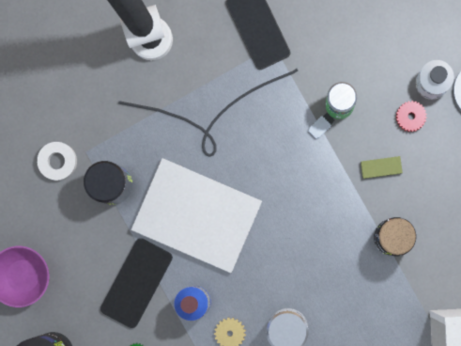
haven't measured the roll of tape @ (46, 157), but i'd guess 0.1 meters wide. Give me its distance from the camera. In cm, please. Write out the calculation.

Physical size ≈ 7.0 cm
Endpoints: (38, 161), (76, 161)
Size in pixels = 76 - 38 = 38 px
Focal length ≈ 1340 px
Depth = focal length * physical size / size in pixels = 1340 * 7.0 / 38 = 246.8 cm
